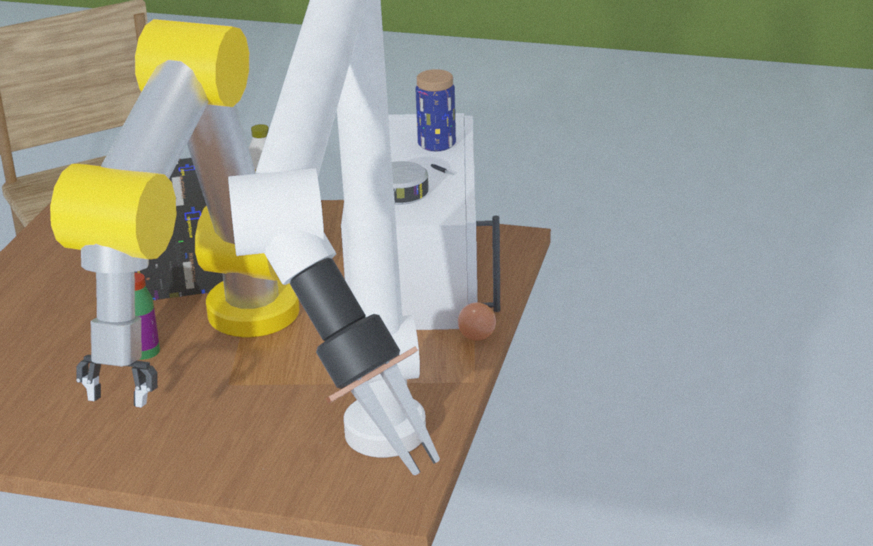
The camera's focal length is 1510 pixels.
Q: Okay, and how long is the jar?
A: 13 cm
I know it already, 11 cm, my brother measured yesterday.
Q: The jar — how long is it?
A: 11 cm
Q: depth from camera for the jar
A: 203 cm
